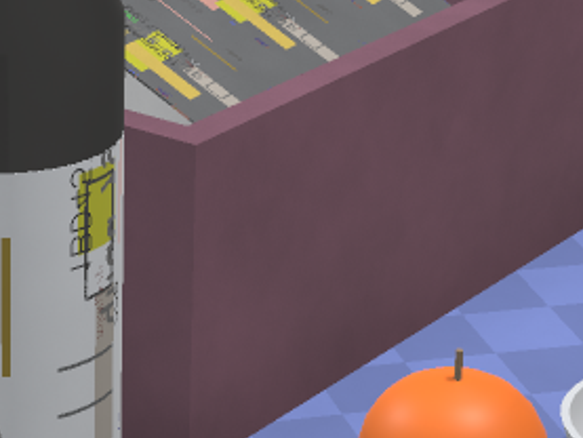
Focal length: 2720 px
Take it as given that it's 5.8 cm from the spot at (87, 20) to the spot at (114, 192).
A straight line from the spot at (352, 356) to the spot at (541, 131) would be 14.6 cm long.
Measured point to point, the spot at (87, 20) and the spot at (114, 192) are 5.8 cm apart.
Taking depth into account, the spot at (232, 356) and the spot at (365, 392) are 7.8 cm apart.
